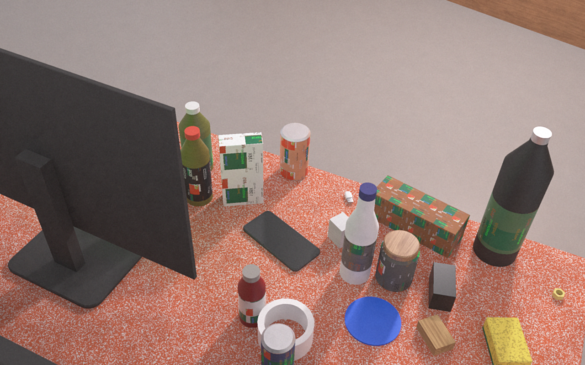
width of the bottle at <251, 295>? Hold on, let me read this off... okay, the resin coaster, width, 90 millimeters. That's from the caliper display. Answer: Roughly 46 millimeters.
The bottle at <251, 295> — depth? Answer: I'd estimate 1012 millimeters.
